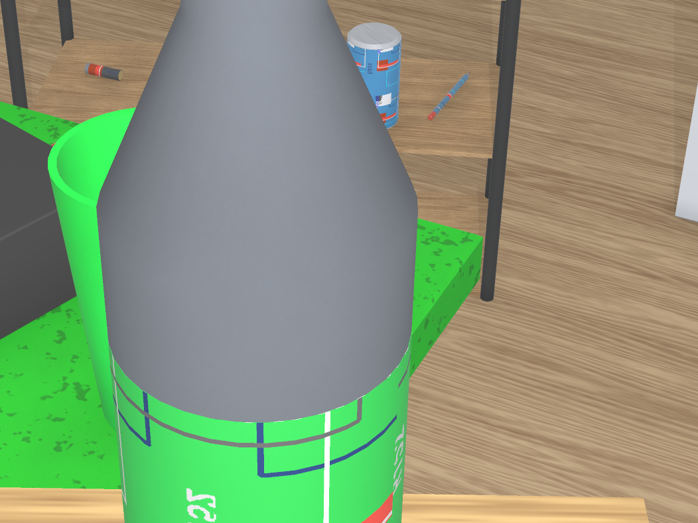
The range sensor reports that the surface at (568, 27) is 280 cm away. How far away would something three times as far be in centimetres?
840 cm

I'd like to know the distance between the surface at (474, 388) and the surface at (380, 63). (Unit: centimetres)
About 43.3 cm

